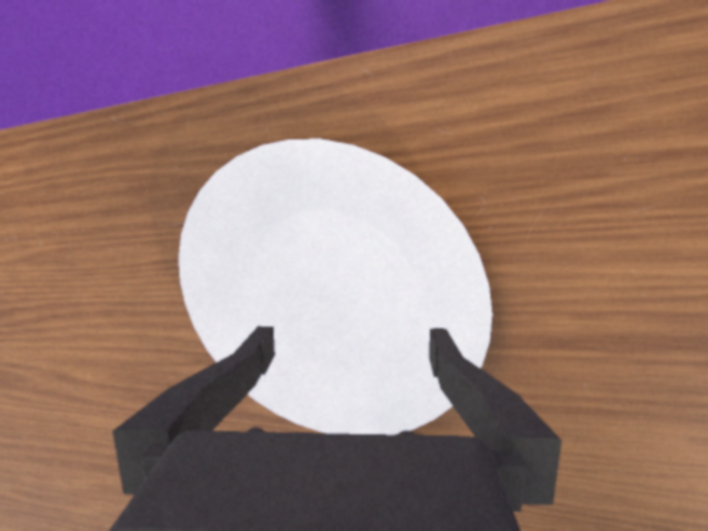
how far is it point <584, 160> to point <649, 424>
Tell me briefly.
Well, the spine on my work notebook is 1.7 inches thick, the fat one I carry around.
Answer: Going straight from point <584, 160> to point <649, 424> covers 7 inches.
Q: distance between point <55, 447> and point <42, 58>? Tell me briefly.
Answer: The 3D distance between point <55, 447> and point <42, 58> comes to 40 inches.
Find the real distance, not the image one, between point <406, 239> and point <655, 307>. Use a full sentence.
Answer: Taking depth into account, point <406, 239> and point <655, 307> are 6 inches apart.
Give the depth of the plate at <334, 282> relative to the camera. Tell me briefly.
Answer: The depth at the plate at <334, 282> is 11 inches.
